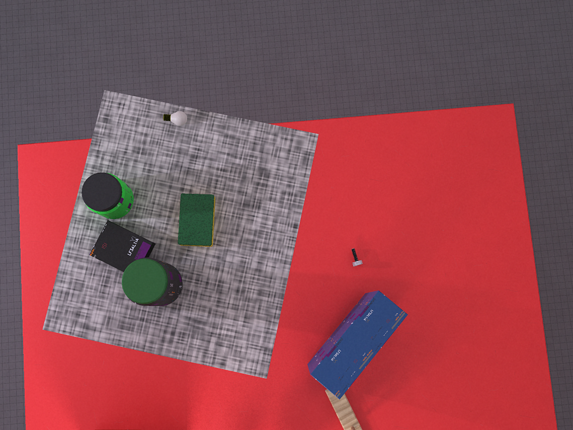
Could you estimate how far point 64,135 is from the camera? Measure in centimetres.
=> 213.2 cm
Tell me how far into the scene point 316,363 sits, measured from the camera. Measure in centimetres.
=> 110.1 cm
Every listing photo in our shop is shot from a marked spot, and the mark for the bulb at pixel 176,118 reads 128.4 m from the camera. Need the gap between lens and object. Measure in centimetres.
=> 128.4 m can't be right. It looks like about 128.4 cm.
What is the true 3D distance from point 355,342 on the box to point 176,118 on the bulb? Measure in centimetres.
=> 54.9 cm
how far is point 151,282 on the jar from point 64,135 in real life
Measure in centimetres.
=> 118.1 cm
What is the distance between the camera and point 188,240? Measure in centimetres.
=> 125.1 cm
